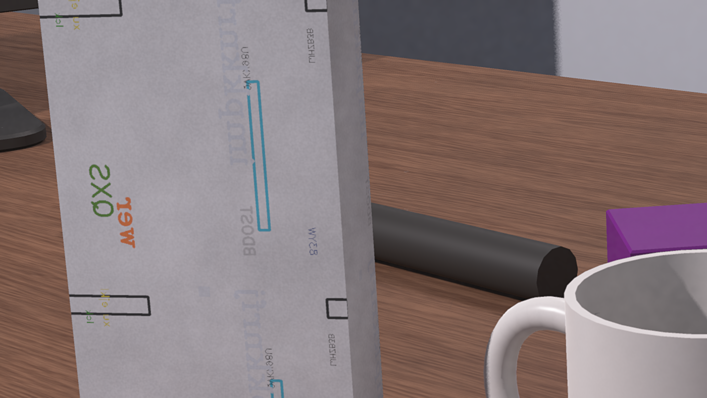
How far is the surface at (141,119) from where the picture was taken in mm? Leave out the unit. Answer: 574
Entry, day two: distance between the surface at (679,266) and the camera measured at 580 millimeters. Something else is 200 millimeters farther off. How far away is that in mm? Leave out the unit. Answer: 780
